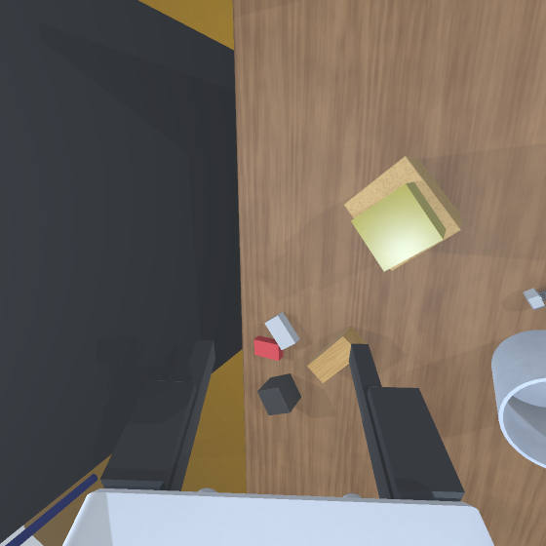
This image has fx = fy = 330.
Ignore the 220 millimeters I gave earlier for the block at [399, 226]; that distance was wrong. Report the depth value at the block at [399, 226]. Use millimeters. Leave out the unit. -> 243
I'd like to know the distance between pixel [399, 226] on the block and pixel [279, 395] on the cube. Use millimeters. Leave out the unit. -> 326
